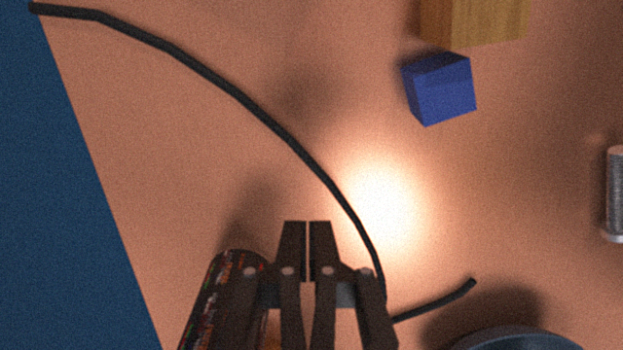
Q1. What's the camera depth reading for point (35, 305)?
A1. 136 cm

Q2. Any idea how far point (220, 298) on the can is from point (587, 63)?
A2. 27 cm

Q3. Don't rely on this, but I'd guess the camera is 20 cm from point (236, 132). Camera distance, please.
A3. 21 cm

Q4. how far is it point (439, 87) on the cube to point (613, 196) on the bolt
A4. 16 cm

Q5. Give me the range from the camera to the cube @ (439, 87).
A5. 17 cm

